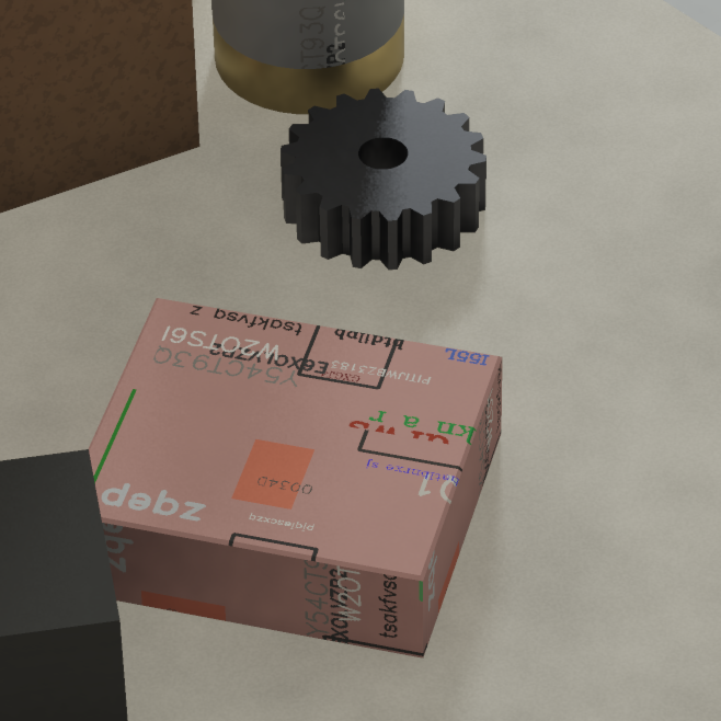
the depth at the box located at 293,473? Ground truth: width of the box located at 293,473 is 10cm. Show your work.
Actual size ≈ 10.0 cm (from the question)
Opposite edges: (94, 438), (474, 509)
Apparent size = √((474 − 94)² + (509 − 438)²) = 387 px
Focal length ≈ 4030 px
Depth = focal length × actual size / apparent size = 4030 × 10.0 / 387 = 104.1 cm
